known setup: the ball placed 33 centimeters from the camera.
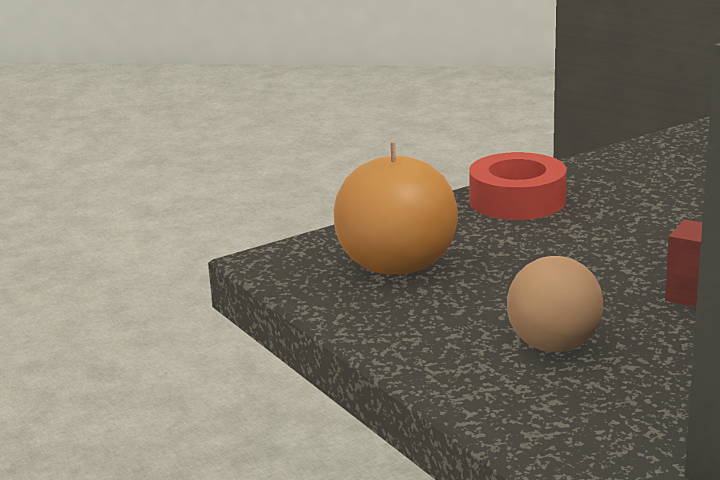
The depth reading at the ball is 33 centimeters.
